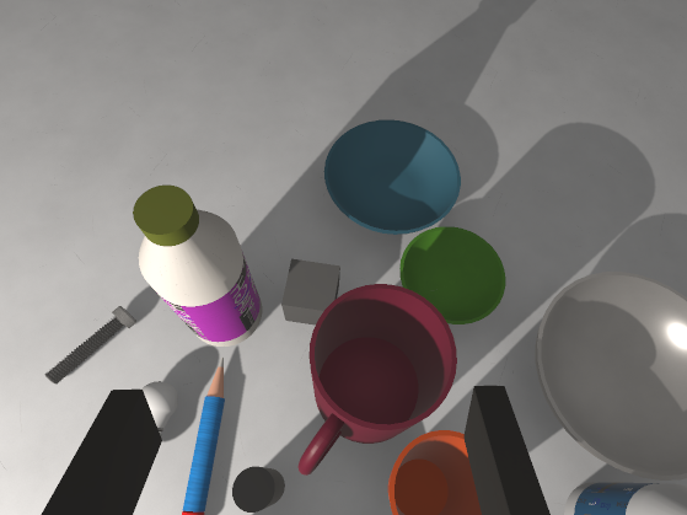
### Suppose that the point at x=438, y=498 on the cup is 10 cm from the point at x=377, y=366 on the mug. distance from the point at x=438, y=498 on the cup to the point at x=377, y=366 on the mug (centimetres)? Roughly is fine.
10

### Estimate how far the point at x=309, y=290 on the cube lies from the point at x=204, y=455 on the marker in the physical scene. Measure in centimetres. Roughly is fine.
13

